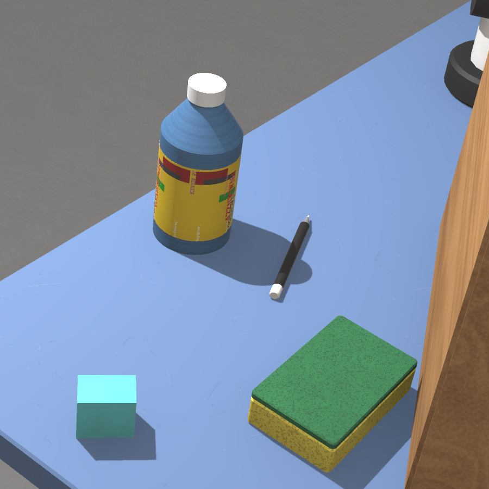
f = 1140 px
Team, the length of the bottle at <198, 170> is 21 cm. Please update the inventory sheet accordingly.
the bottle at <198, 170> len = 21 cm
